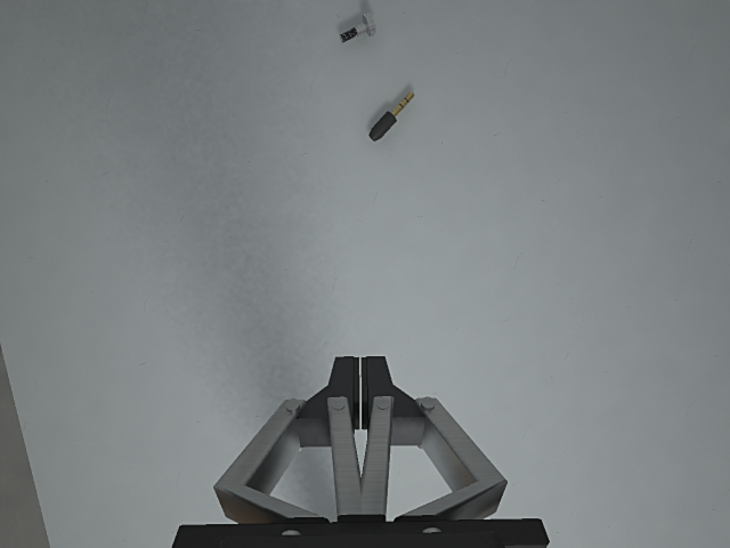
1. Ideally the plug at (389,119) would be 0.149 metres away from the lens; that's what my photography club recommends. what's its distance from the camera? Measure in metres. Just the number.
0.361
